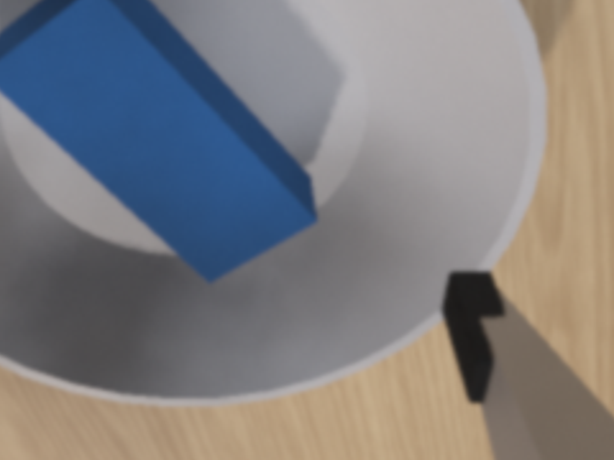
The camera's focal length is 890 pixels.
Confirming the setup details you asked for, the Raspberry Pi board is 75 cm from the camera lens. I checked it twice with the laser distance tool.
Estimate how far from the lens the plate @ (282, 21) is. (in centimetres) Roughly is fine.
~18 cm.

